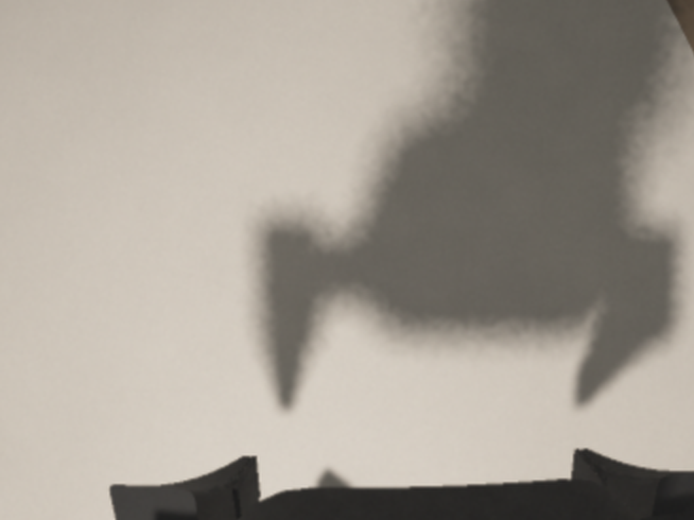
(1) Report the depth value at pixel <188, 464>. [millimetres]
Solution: 169
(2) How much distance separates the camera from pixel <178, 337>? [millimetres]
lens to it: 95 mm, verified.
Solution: 95
